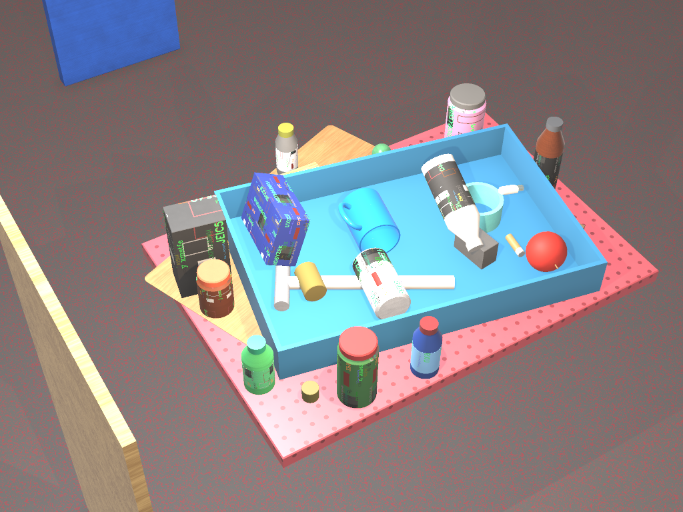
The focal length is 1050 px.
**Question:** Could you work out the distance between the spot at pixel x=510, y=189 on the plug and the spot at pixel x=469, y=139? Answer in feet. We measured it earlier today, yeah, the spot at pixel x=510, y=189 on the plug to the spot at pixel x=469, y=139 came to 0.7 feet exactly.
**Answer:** 0.7

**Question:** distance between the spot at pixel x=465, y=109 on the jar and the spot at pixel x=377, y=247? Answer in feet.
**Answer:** 1.5

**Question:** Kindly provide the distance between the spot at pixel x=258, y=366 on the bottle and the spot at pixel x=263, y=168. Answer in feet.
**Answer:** 7.3

